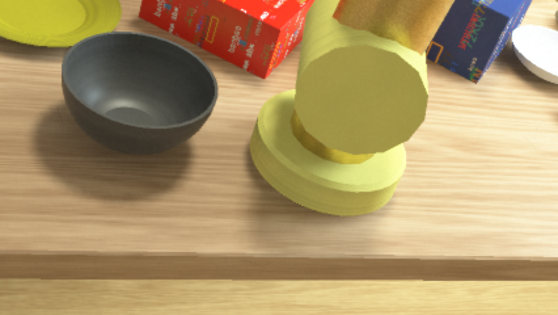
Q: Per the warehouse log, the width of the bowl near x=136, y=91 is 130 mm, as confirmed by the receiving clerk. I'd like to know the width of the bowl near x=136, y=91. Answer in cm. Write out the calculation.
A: Actual size ≈ 13.0 cm (your figure)
There's nothing to calculate: the width is 13.0 cm.
